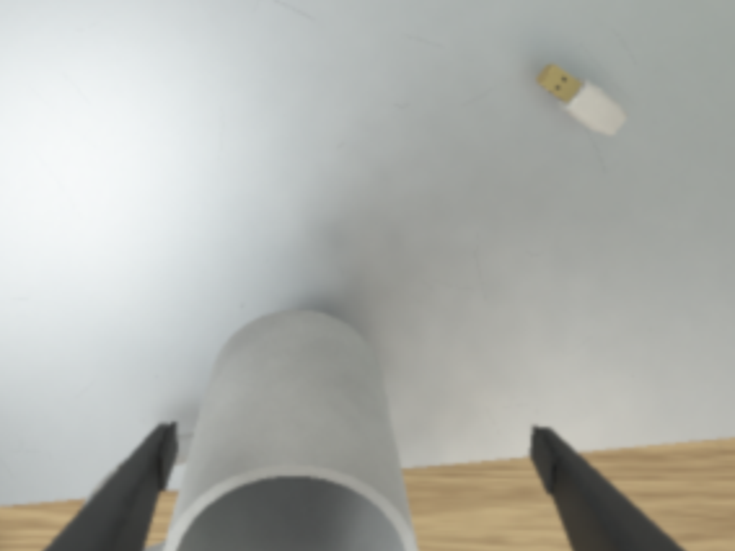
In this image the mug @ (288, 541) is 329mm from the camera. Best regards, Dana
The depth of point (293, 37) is 296mm.
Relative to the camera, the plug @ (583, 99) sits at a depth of 302mm.
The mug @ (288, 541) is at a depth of 329mm.
